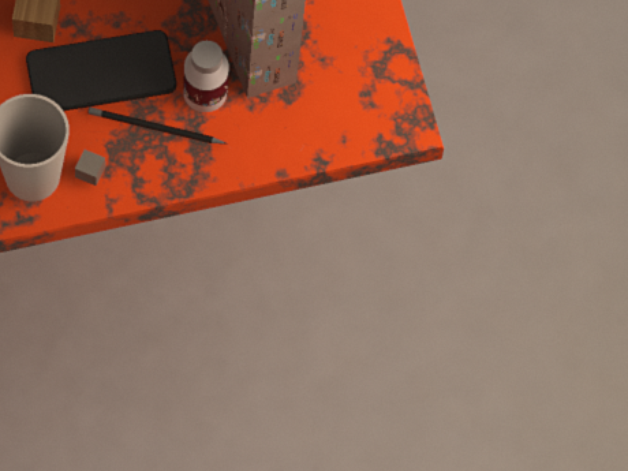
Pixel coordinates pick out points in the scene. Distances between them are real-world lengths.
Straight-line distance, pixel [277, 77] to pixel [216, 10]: 0.1 m.
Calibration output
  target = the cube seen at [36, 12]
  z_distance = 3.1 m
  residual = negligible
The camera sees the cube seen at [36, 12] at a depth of 3.1 m.
